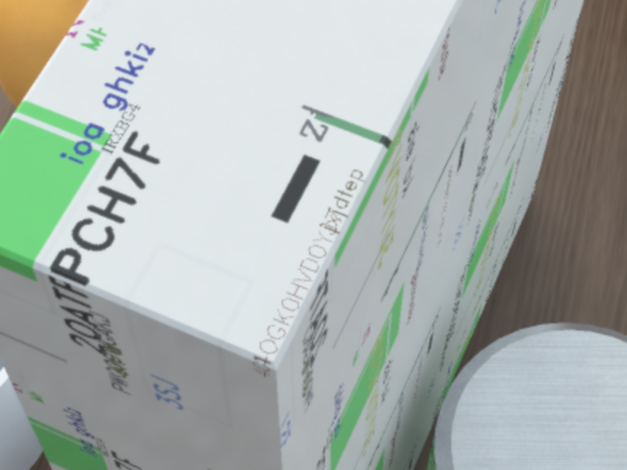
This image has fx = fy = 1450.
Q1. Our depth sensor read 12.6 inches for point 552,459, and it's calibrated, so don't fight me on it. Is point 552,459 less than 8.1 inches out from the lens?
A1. no

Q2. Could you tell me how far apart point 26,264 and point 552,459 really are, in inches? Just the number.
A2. 6.8

